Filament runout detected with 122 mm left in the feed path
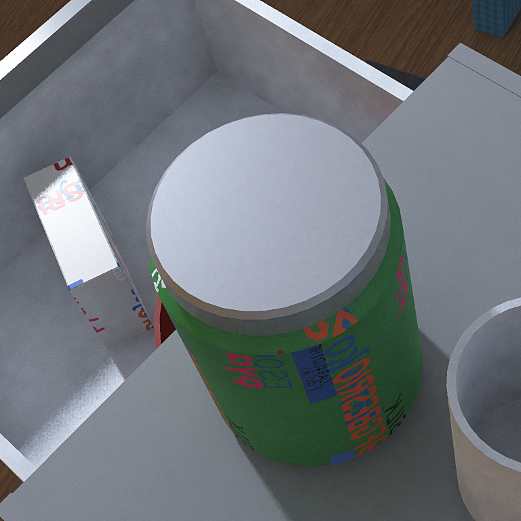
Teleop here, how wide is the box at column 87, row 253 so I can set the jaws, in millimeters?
32 mm.
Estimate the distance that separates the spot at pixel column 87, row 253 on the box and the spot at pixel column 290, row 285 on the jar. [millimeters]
264 mm.
